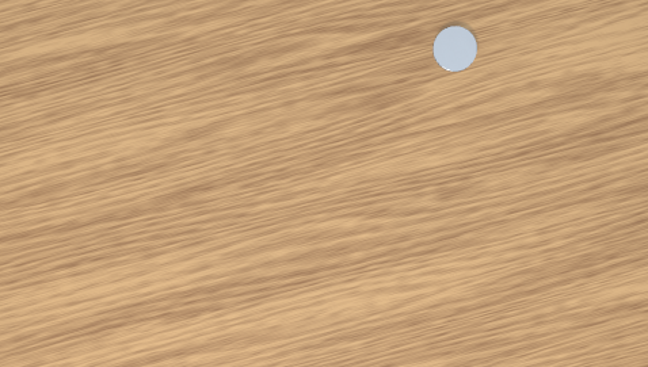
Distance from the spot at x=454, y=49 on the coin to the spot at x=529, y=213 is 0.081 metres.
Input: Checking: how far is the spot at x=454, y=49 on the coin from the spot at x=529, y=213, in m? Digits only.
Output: 0.081
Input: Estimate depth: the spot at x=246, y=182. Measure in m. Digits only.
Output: 0.264
